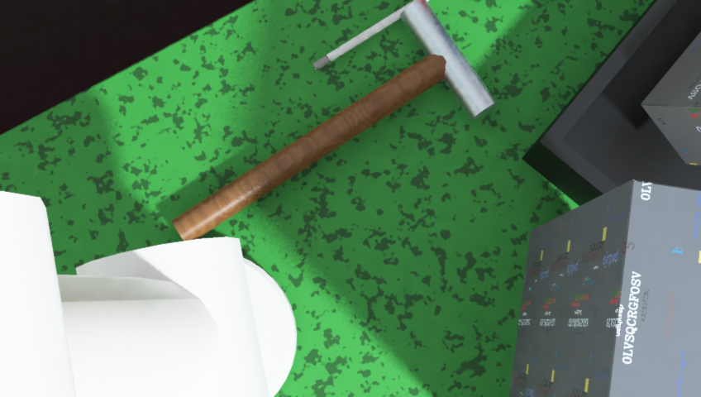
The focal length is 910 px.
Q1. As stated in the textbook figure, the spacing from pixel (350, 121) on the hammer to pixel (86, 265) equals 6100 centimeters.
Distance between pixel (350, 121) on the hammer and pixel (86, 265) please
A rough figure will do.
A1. It looks closer to 28 centimeters, so I'd double-check that 6100 centimeters.

